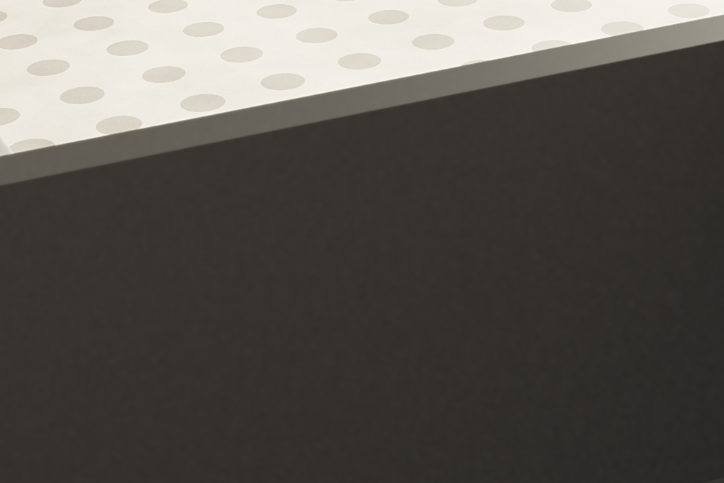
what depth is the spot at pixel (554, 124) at 15.2 inches
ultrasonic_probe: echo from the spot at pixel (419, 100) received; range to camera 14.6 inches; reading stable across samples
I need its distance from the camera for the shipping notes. 14.6 inches
